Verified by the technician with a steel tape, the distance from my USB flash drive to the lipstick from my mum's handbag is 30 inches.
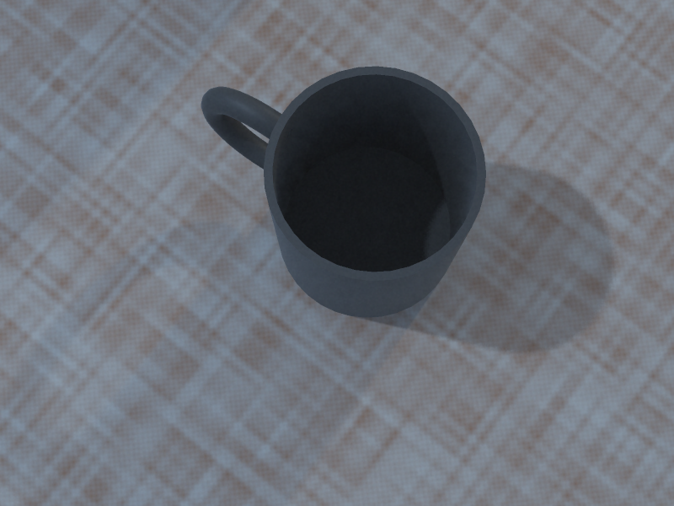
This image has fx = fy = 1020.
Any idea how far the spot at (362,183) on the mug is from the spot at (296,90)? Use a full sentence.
The 3D distance between the spot at (362,183) on the mug and the spot at (296,90) comes to 2 inches.
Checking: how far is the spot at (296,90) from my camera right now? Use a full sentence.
The camera sees the spot at (296,90) at a depth of 17.3 inches.
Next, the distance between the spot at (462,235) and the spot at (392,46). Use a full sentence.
Between the spot at (462,235) and the spot at (392,46), the distance is 5.3 inches.
